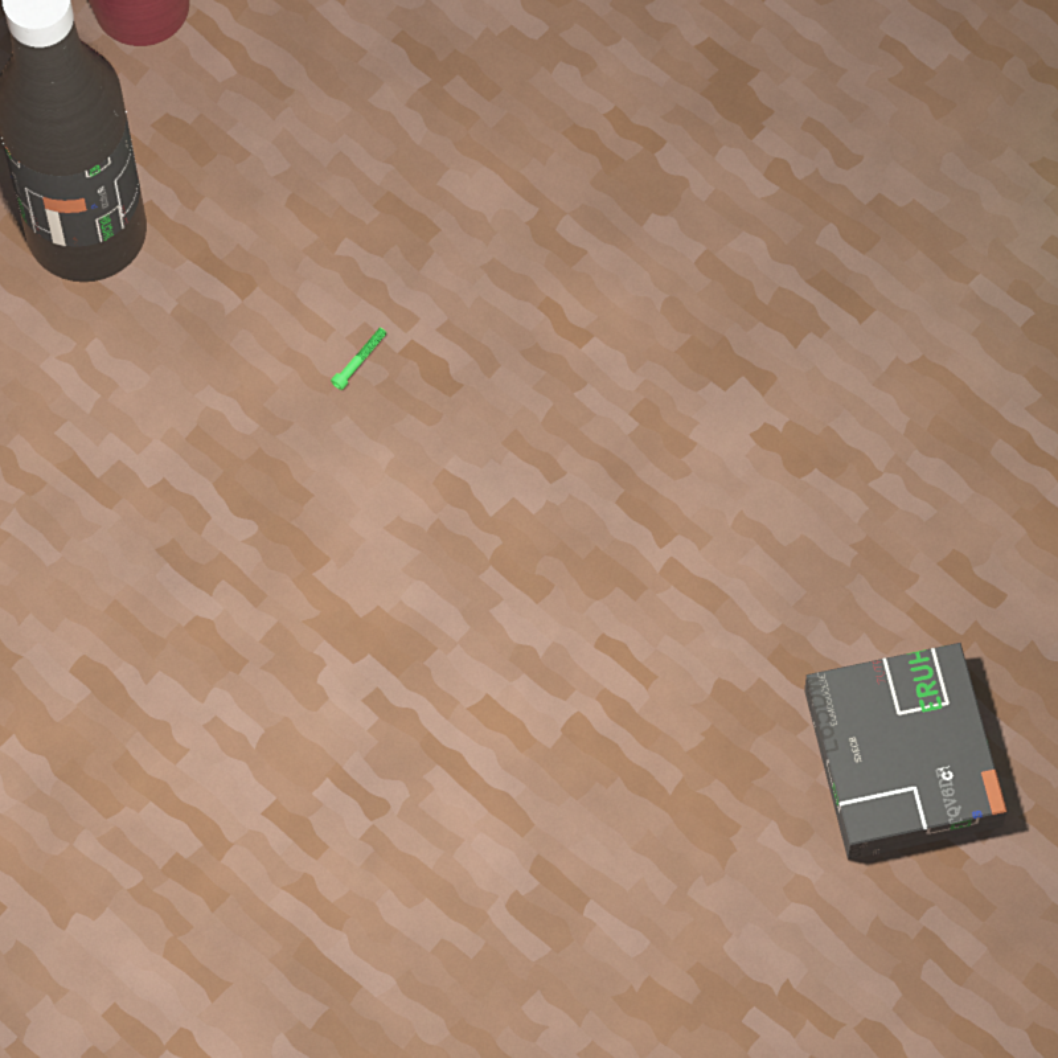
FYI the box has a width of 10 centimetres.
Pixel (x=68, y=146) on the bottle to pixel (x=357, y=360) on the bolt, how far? approximately 25 centimetres
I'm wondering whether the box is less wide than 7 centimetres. no
